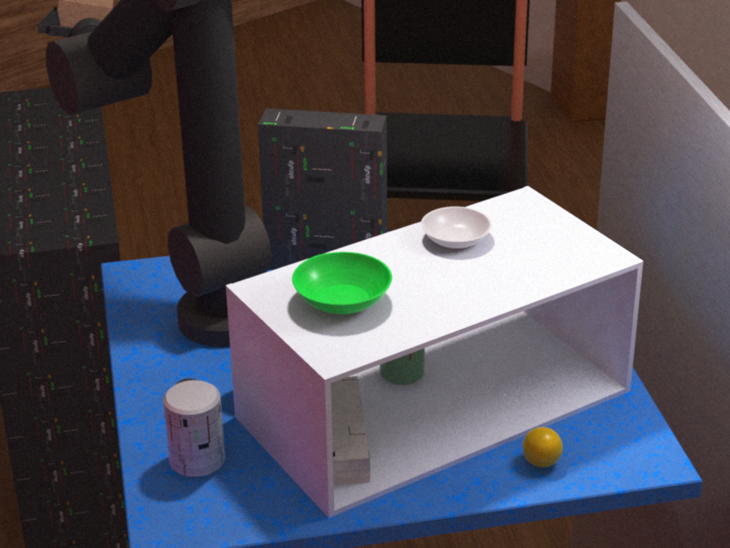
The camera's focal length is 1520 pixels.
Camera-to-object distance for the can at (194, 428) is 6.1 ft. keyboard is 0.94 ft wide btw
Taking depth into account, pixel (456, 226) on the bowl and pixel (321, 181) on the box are 1 ft apart.
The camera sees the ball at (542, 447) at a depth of 6.2 ft.
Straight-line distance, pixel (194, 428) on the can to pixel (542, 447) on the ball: 1.4 ft.
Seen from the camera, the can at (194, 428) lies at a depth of 6.1 ft.
